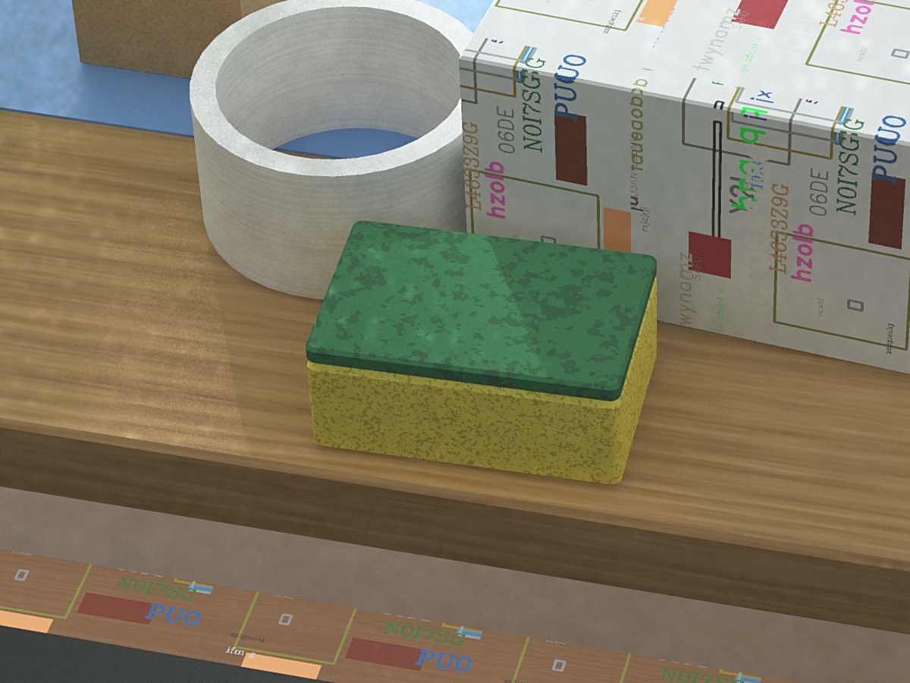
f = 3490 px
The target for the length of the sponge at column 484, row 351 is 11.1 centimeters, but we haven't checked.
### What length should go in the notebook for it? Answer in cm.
Approx. 10.1 centimeters.

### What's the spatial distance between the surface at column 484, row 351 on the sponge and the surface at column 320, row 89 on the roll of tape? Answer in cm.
Approx. 16 centimeters.

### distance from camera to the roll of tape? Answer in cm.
Approx. 110.4 centimeters.

